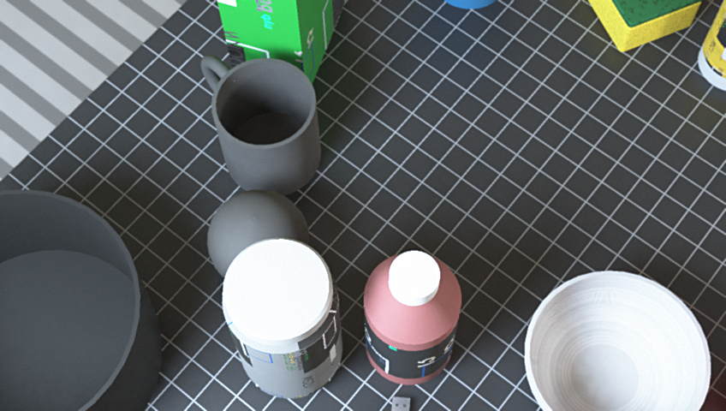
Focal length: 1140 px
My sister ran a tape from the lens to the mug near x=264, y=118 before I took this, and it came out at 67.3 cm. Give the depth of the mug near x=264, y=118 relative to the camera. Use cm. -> 67.3 cm
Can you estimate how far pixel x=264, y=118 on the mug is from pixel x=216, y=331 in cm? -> 13.3 cm
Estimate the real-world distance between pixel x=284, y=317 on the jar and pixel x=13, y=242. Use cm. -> 19 cm
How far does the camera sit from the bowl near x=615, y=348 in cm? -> 61.2 cm
